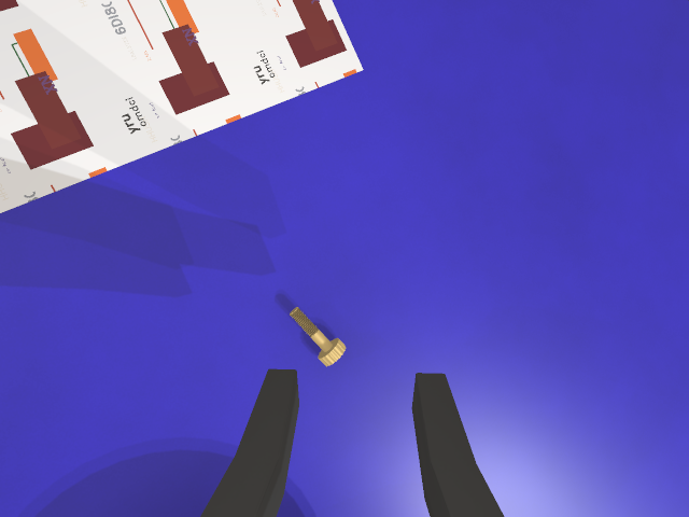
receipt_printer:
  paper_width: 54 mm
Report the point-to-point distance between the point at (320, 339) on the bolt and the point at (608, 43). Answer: roughly 219 mm
